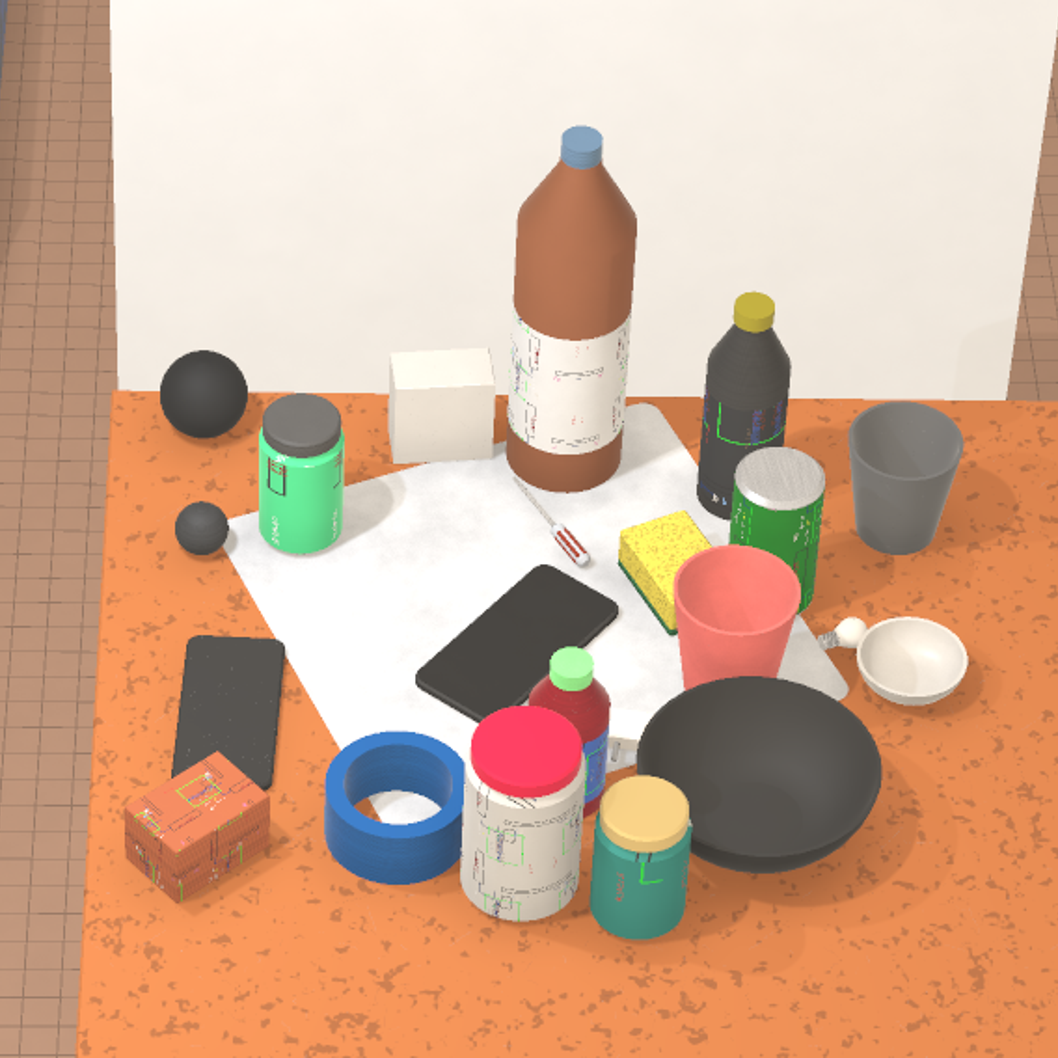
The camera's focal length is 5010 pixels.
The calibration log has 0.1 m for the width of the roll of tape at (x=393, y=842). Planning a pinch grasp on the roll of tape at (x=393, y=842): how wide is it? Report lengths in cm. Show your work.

True span = 10.0 cm (from the question)
So the width is 10.0 cm.
